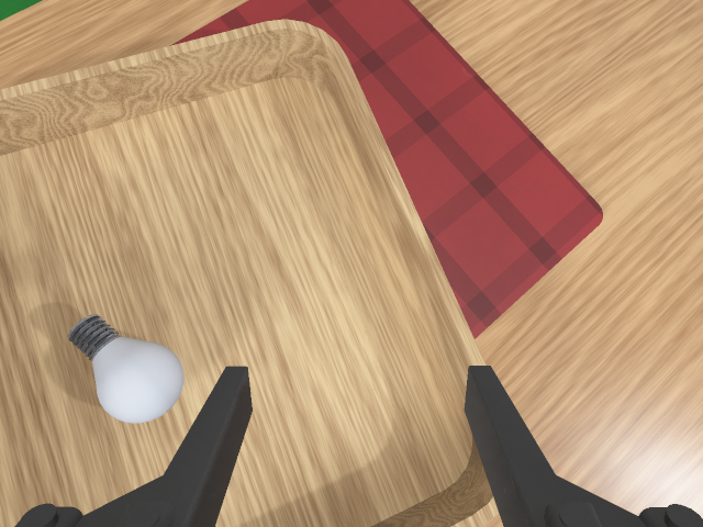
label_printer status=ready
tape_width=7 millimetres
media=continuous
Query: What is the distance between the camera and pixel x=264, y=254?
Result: It's about 250 millimetres away.
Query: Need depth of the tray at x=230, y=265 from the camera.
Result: The tray at x=230, y=265 sits about 246 millimetres away.
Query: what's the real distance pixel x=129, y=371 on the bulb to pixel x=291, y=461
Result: Just about 90 millimetres.
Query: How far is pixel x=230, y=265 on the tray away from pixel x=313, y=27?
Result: It's about 134 millimetres.
